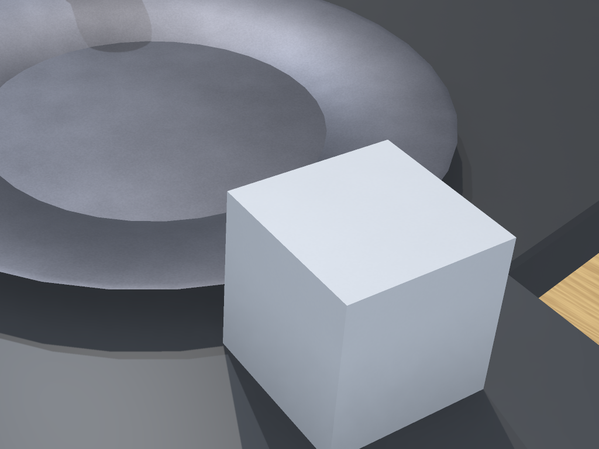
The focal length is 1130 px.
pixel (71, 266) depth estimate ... 35 cm
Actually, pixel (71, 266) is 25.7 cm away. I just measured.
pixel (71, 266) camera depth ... 25.7 cm
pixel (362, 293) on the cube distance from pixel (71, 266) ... 8.2 cm
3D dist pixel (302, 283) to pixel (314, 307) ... 0.5 cm
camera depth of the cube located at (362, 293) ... 20.6 cm
